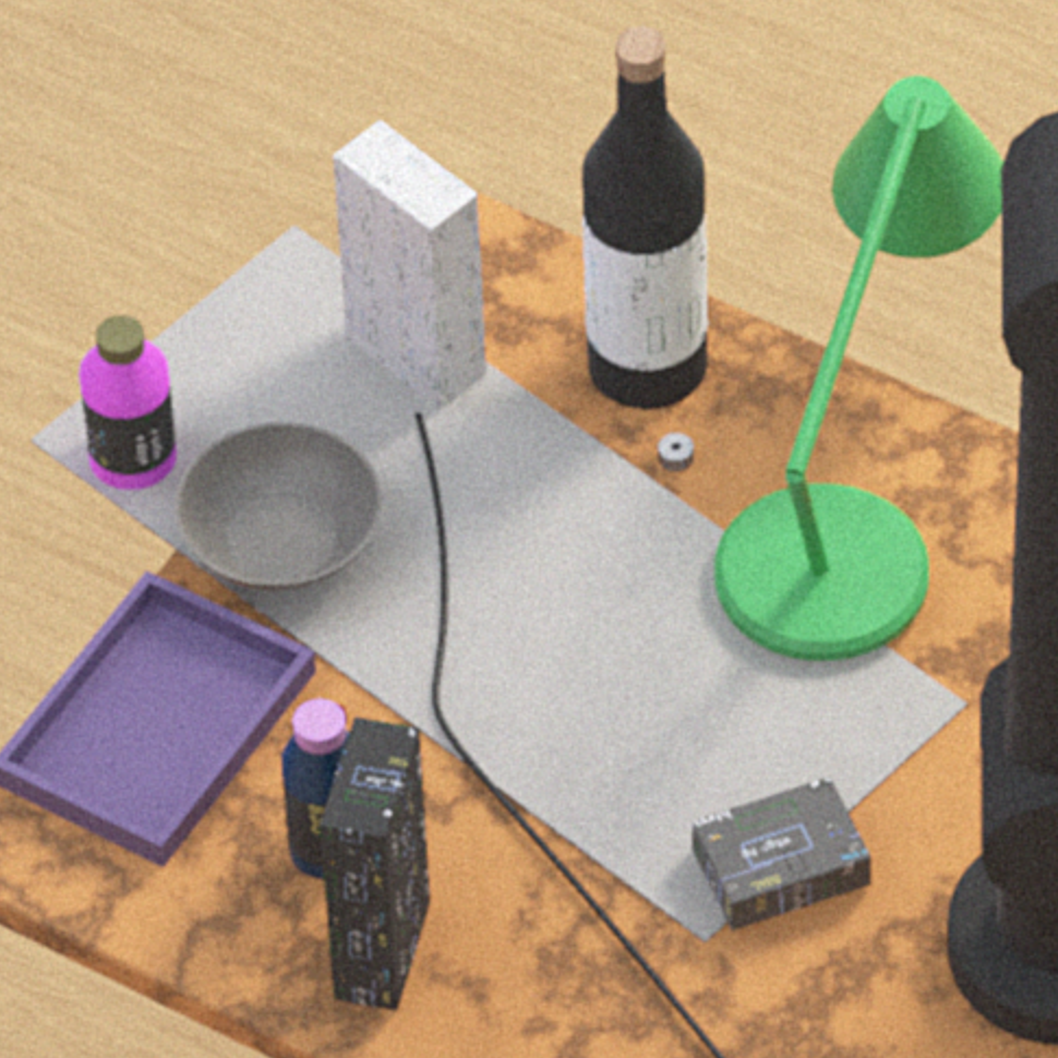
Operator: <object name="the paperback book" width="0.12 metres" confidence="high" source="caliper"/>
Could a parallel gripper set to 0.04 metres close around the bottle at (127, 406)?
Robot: no
